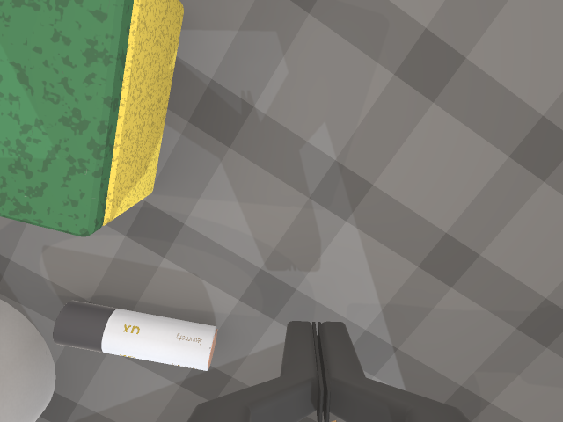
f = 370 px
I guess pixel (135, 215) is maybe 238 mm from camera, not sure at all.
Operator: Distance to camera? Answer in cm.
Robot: 11.9 centimeters
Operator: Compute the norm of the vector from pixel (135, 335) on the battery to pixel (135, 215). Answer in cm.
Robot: 3.8 centimeters
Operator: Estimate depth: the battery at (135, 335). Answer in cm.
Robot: 11.7 centimeters
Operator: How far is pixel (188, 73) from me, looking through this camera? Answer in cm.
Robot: 10.6 centimeters
